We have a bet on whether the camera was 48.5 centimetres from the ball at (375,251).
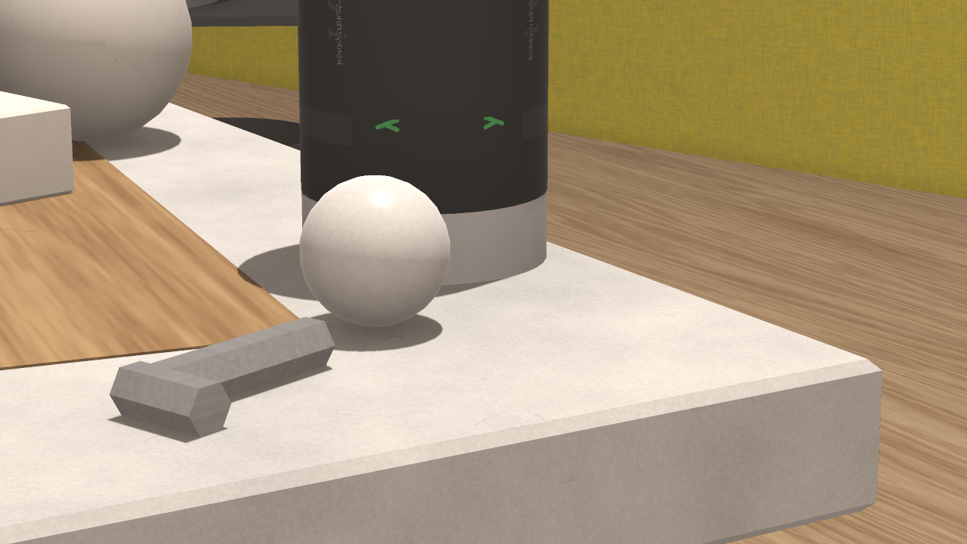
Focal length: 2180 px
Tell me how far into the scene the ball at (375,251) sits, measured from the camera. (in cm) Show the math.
Actual span: about 2.8 cm
Endpoints: (300, 251), (449, 251)
Span in pixels = 449 - 300 = 149 px
Depth = focal length * actual span / span in pixels = 2180 * 2.8 / 149 = 41.0 cm
